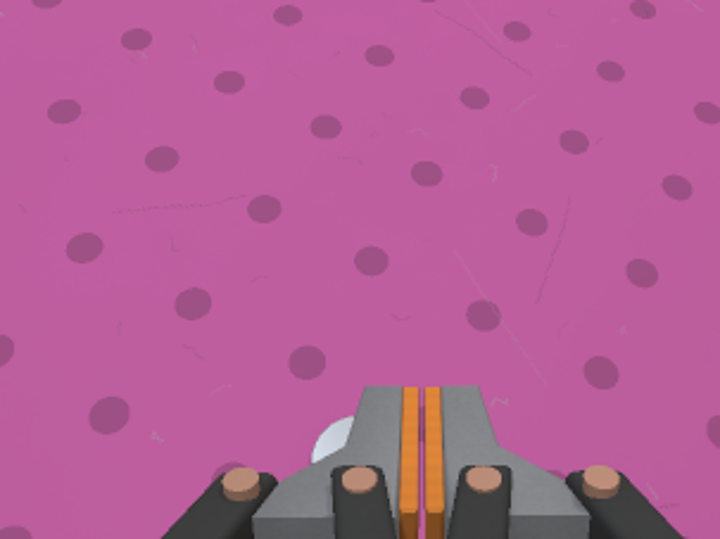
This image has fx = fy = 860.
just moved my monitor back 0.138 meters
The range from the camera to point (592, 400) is 0.236 meters.
